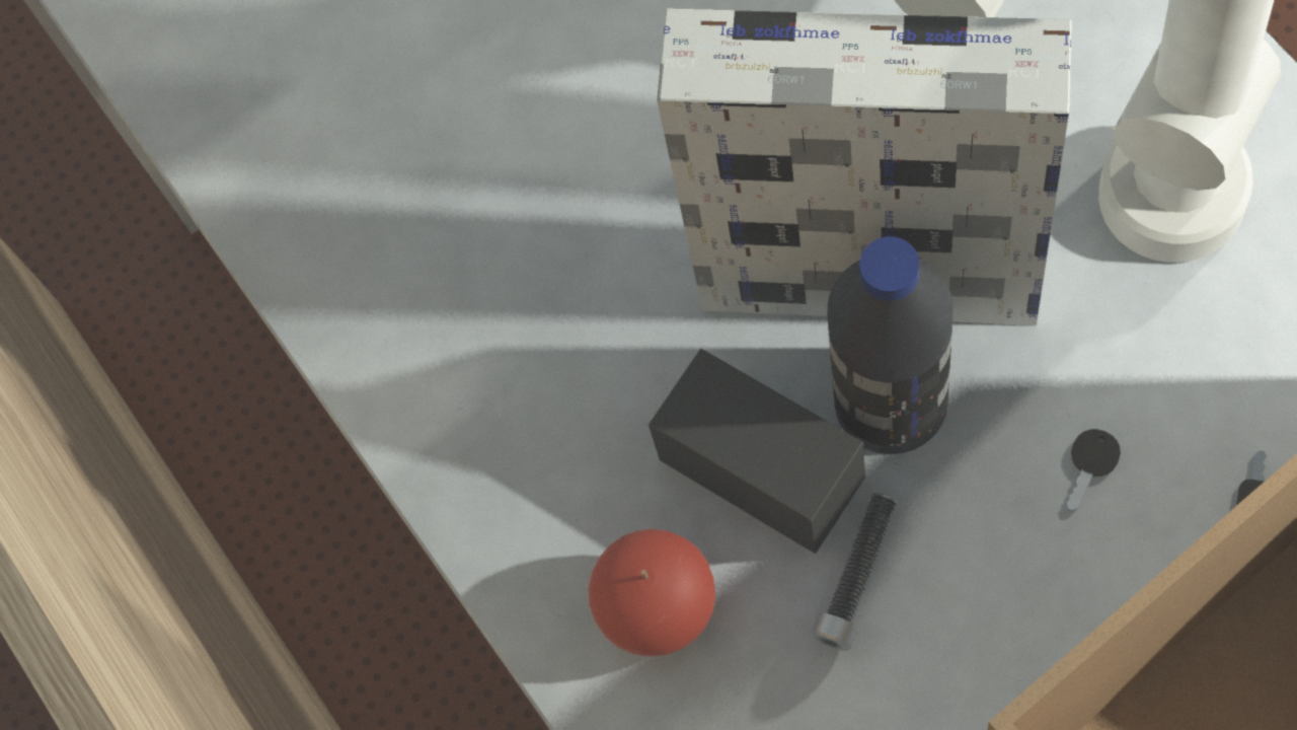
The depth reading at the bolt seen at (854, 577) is 1.26 m.
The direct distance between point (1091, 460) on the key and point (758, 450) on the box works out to 0.2 m.
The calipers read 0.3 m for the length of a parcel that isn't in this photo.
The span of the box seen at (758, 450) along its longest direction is 0.12 m.
